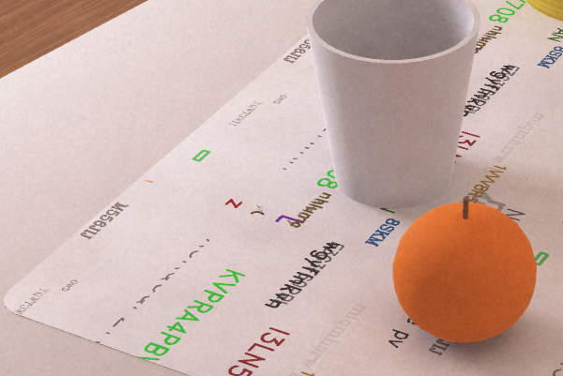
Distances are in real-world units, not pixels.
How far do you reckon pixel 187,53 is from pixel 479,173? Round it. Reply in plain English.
Around 0.2 metres.
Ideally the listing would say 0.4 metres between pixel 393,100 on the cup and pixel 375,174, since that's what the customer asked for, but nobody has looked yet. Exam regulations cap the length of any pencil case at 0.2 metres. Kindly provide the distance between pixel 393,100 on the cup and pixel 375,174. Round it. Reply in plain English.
Close to 0.05 metres.
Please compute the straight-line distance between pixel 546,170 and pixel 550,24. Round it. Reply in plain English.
0.15 metres or so.
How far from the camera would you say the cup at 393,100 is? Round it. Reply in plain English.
Approximately 1.04 metres.
